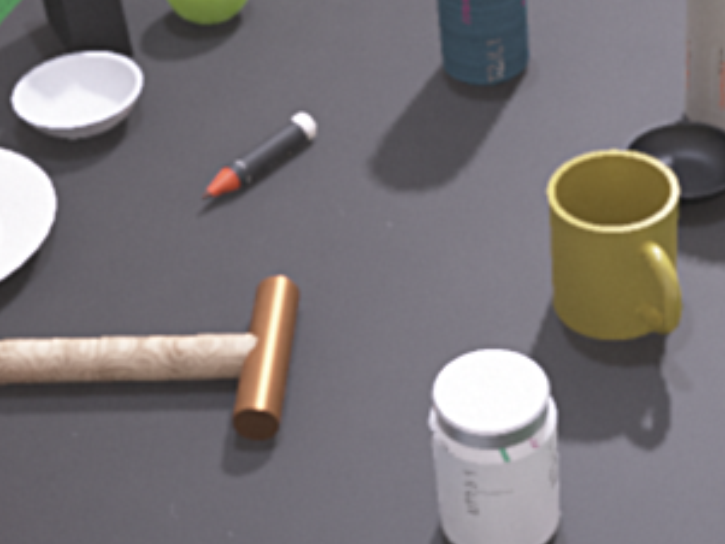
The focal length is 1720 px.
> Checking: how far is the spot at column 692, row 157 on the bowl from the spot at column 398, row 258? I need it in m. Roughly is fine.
0.21 m.
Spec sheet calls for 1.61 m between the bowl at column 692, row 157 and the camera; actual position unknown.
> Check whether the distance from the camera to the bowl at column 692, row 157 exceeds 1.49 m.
No.
